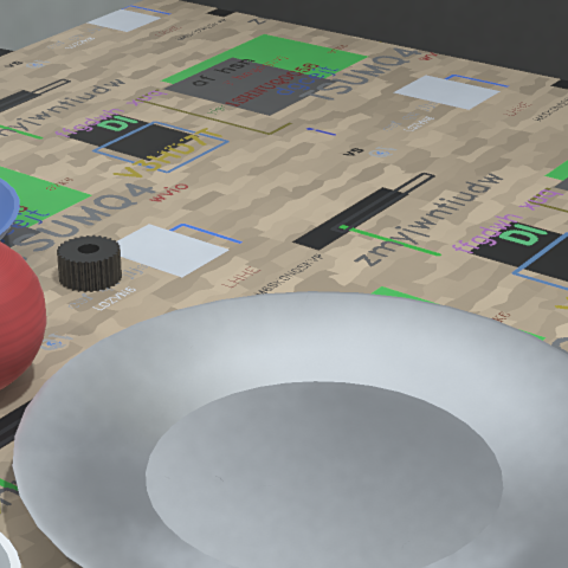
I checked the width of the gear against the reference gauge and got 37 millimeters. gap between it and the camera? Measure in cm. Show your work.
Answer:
True span = 3.7 cm (your figure)
Edge pixels: (58, 263), (120, 263)
Span in pixels = 120 − 58 = 62 px
Focal length ≈ 1600 px
Distance from the camera = focal length × true span ÷ span in pixels = 1600 × 3.7 ÷ 62 = 95.5 cm
